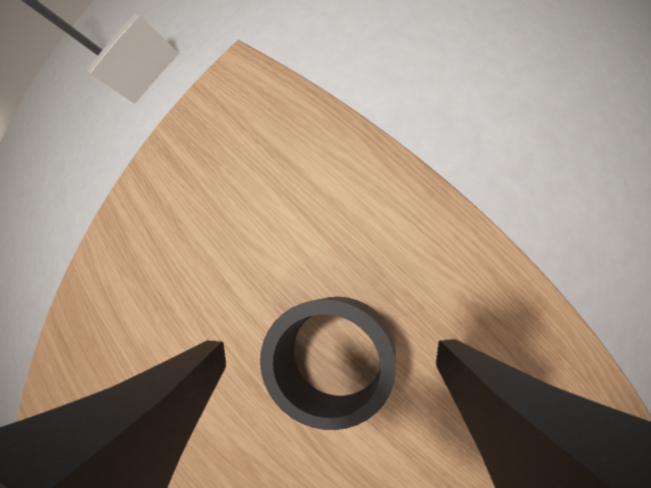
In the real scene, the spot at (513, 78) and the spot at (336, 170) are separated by 1260 millimeters, point to point.
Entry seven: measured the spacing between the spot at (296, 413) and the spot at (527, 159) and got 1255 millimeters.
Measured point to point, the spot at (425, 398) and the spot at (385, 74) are 1315 millimeters apart.
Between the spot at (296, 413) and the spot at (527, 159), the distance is 1255 millimeters.
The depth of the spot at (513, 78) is 1063 millimeters.
